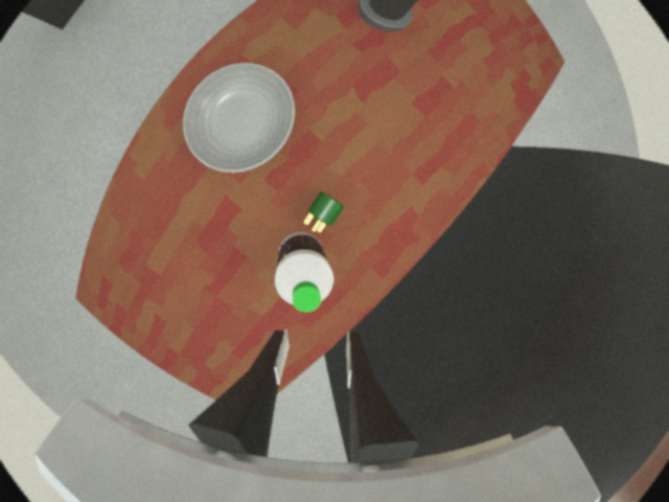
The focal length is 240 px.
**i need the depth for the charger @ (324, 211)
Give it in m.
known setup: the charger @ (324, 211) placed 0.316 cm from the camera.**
It looks closer to 0.316 meters, so I'd double-check that 0.316 cm.

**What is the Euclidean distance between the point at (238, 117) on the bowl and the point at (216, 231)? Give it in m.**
approx. 0.171 meters

